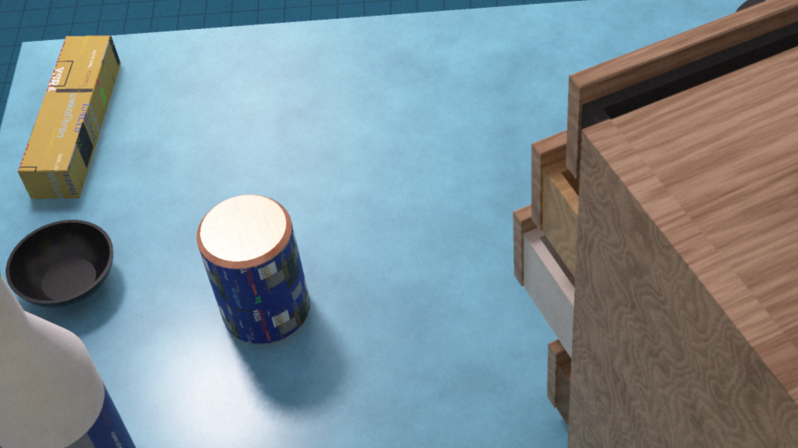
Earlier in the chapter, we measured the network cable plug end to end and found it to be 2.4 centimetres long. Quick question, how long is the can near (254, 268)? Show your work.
Distance from the camera ≈ 97.2 cm
Edges: (232, 197), (280, 340)
Size in the image = √((280 - 232)² + (340 - 197)²) = 151 px
Focal length ≈ 1210 px
Actual size = distance from the camera · size in the image / focal length = 97.2 · 151 / 1210 = 12.1 cm
